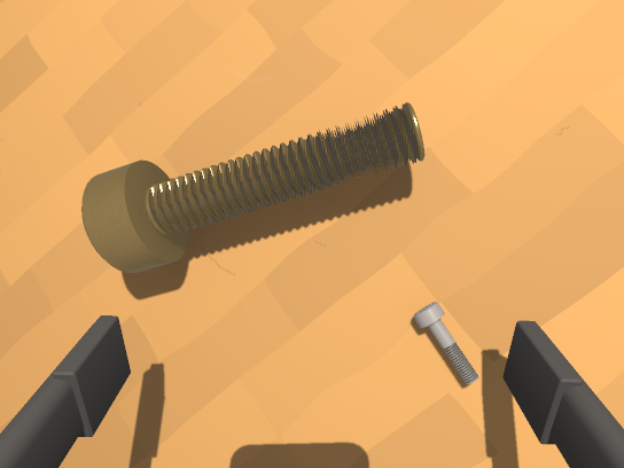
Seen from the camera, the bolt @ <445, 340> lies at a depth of 13 cm.
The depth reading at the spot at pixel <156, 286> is 16.2 cm.
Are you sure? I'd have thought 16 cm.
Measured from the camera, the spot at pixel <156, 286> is 16.2 cm away.
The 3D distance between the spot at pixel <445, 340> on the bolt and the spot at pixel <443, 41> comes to 10.8 cm.
